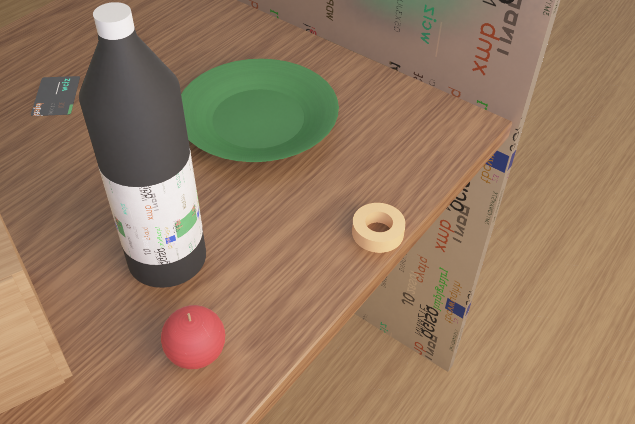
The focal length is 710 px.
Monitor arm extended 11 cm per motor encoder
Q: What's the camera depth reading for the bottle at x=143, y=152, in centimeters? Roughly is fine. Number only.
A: 63
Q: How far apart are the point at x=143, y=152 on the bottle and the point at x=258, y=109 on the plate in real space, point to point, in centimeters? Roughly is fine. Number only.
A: 36
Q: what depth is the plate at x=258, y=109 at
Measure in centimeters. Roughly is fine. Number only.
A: 97
